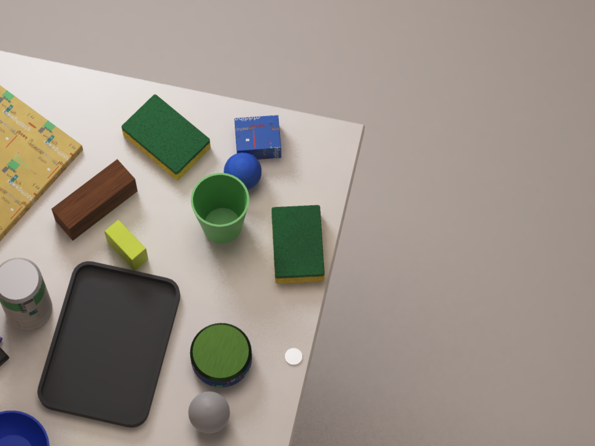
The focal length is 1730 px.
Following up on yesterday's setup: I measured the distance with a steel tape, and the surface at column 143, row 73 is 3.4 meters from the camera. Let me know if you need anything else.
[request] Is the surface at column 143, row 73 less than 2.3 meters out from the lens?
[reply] No
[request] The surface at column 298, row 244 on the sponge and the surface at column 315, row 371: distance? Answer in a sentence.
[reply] I get 0.7 meters.
